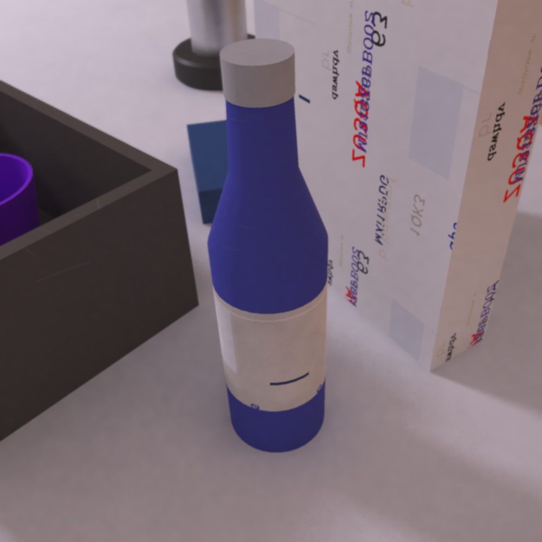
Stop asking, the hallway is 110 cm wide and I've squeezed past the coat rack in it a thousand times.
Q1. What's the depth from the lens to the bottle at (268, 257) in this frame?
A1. 27.8 cm

